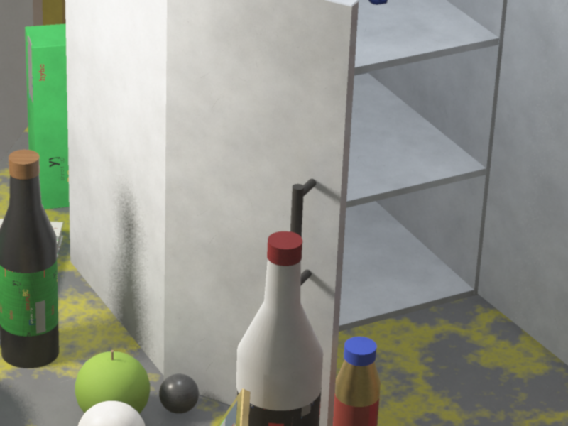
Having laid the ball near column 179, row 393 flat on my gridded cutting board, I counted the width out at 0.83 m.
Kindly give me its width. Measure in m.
It looks closer to 0.04 m, so I'd double-check that 0.83 m.

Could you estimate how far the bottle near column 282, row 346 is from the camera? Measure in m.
approx. 1.73 m

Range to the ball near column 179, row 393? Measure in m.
approx. 1.97 m

